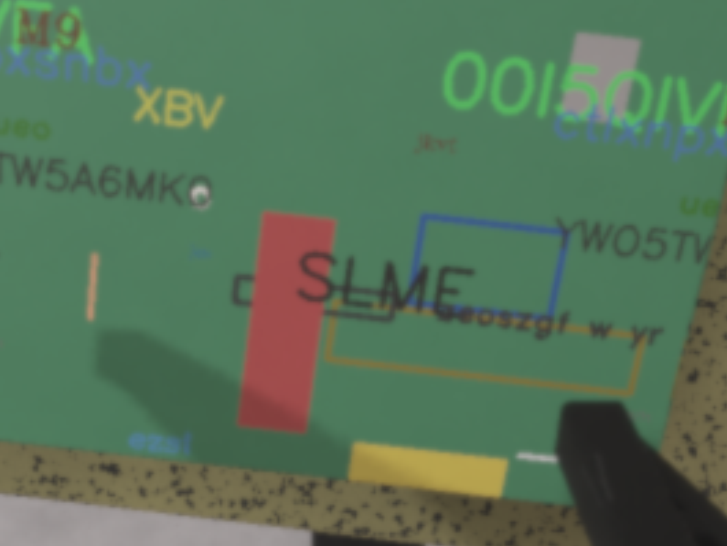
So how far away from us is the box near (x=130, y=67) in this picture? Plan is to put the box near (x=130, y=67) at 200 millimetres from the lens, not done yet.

166 millimetres

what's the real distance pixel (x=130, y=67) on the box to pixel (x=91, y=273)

33 millimetres

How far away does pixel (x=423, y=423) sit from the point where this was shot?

190 millimetres

